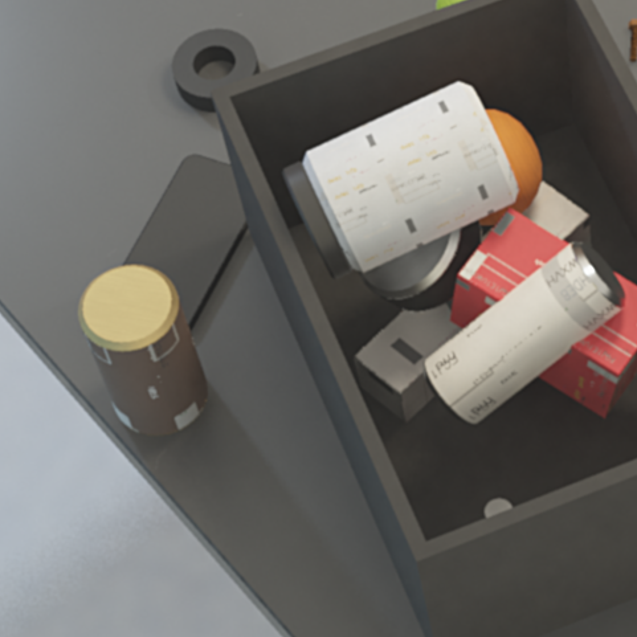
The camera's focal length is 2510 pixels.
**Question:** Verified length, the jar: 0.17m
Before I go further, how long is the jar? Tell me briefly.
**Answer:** 0.17m end to end.

